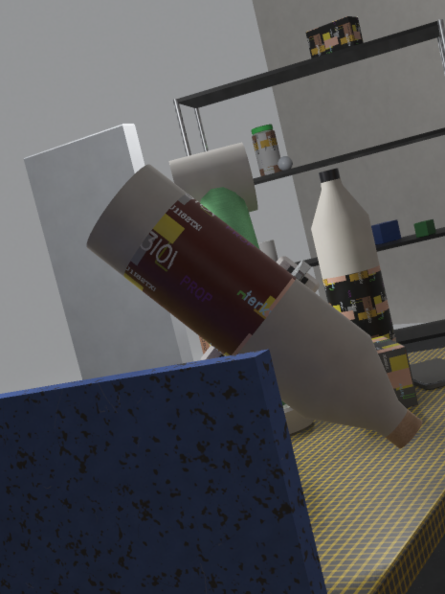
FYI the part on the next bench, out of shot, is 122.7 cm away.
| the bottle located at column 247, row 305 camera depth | 74.6 cm |
